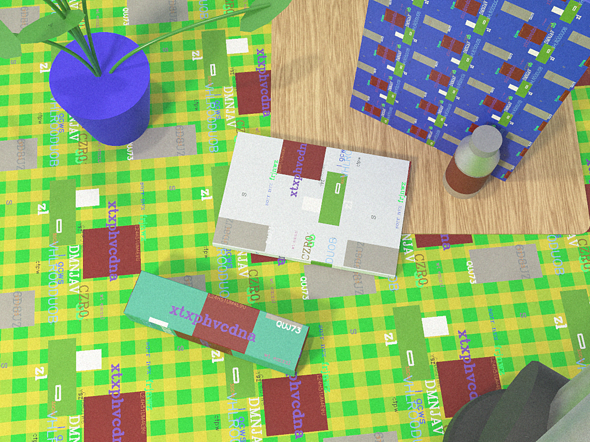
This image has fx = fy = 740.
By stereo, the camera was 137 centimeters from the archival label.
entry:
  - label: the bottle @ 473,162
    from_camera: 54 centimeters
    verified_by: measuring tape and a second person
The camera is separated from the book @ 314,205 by 58 centimeters.
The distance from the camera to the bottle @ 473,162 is 54 centimeters.
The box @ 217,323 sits 53 centimeters from the camera.
